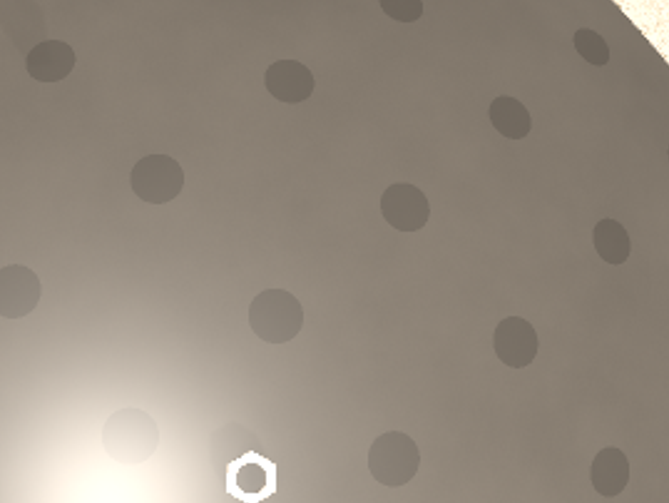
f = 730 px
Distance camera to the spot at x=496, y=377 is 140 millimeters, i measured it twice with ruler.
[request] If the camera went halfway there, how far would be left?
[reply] 70 millimeters
